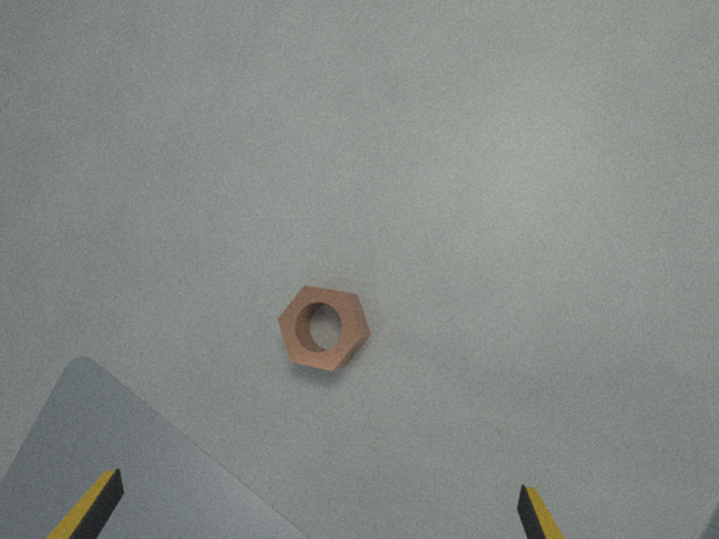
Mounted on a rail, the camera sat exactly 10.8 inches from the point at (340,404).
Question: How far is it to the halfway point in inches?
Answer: 5.4

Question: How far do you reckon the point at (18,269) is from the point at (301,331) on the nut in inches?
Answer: 9.2

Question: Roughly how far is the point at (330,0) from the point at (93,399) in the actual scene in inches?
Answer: 12

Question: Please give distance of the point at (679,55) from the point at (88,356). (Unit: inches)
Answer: 15.7

